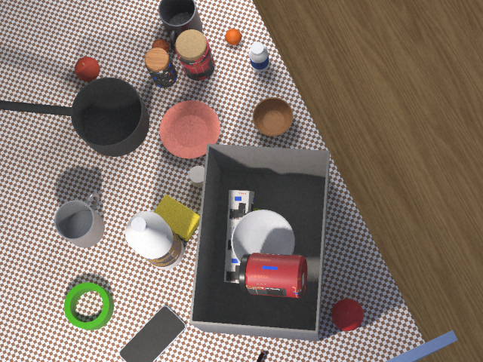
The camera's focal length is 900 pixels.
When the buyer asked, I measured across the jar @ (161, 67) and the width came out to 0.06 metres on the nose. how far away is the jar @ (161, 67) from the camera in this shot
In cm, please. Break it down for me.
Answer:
Actual size ≈ 6.0 cm (as stated)
Endpoints: (149, 73), (171, 62)
Apparent size = √((171 - 149)² + (73 - 62)²) = 25 px
Depth = focal length · actual size / apparent size = 900 · 6.0 / 25 = 216.0 cm
